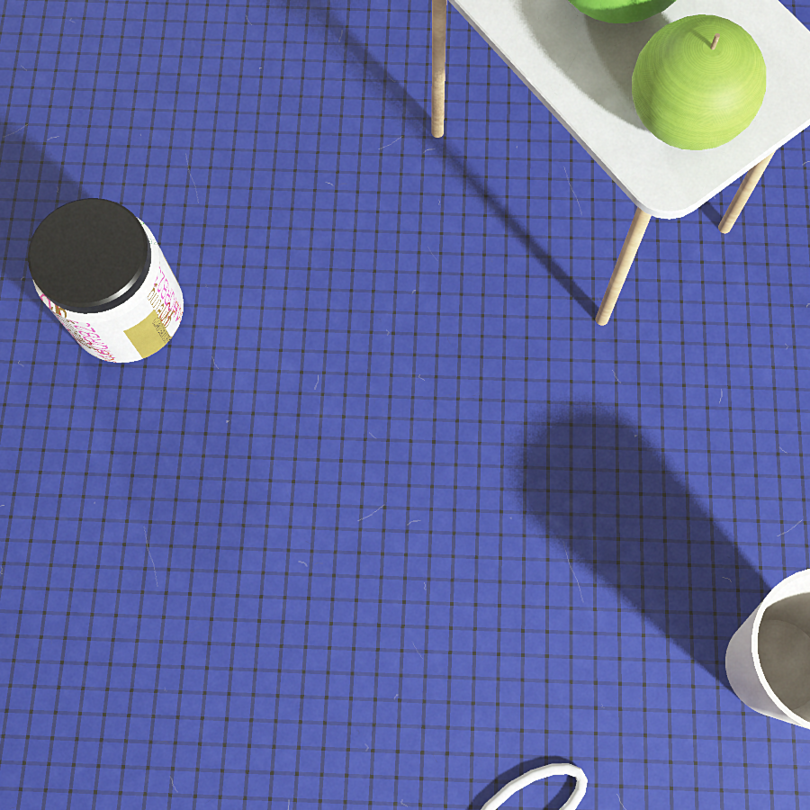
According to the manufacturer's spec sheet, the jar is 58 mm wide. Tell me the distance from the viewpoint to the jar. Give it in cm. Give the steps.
Physical size = 5.8 cm (from the question)
Edge pixels: (59, 320), (154, 239)
Apparent size = √((154 - 59)² + (320 - 239)²) = 125 px
Focal length ≈ 1140 px
Distance from the camera = focal length · physical size / apparent size = 1140 · 5.8 / 125 = 52.9 cm
